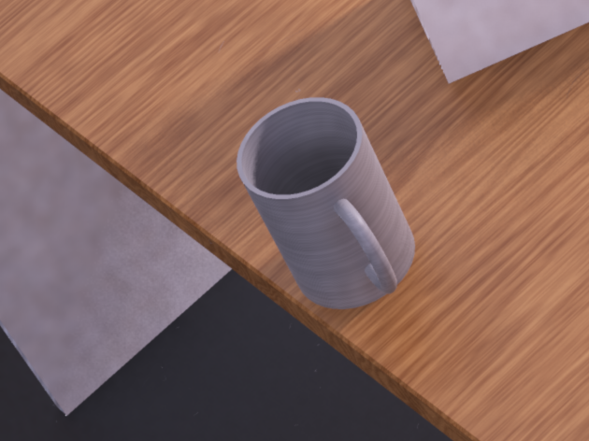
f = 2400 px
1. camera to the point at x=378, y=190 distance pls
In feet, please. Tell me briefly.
Close to 4.6 ft.
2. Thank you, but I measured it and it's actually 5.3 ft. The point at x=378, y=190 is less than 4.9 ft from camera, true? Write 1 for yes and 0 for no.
0
